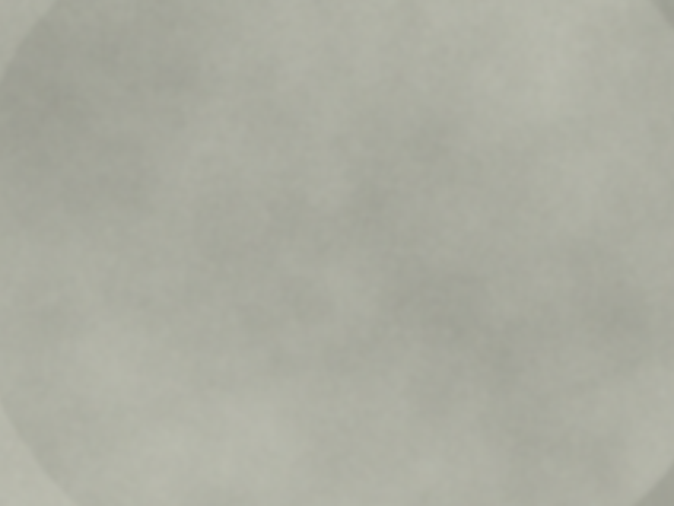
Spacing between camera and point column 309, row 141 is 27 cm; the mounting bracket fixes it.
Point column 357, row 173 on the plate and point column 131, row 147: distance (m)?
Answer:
Straight line: 0.041 m.
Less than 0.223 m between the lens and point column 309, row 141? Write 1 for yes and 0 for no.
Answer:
0
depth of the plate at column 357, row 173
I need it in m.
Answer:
The camera is 0.271 m from the plate at column 357, row 173.
